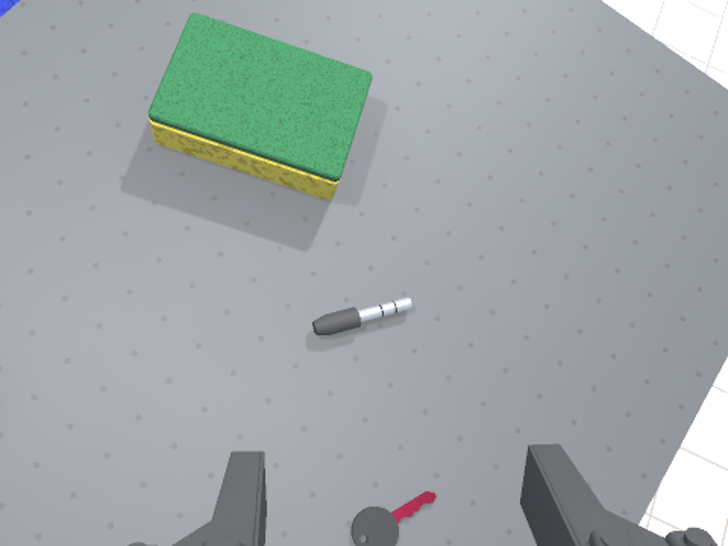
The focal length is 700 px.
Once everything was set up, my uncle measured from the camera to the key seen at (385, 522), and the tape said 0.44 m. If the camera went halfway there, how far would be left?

0.22 m

